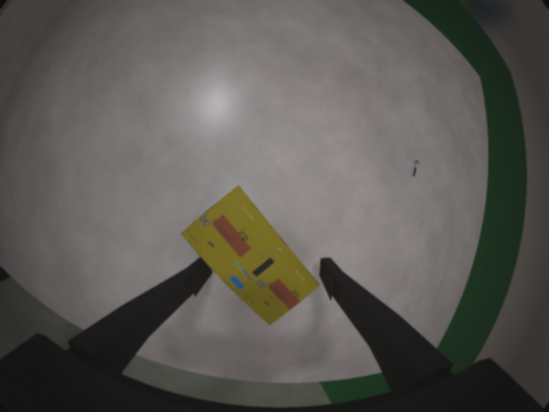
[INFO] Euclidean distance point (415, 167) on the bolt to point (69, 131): 376 mm
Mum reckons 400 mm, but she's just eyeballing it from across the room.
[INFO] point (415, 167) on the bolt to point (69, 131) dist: 376 mm
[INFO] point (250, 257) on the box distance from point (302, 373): 180 mm
